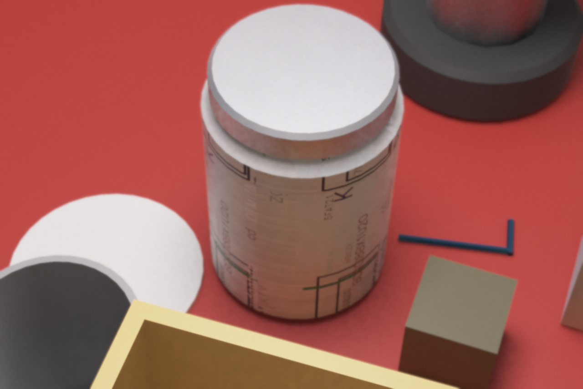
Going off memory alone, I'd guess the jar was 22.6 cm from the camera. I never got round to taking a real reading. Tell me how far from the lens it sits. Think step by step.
Real span ≈ 8.0 cm
Opposite edges: (204, 149), (395, 173)
Span in pixels = √((395 - 204)² + (173 - 149)²) = 193 px
Focal length ≈ 1120 px
Distance = focal length × real span / span in pixels = 1120 × 8.0 / 193 = 46.4 cm
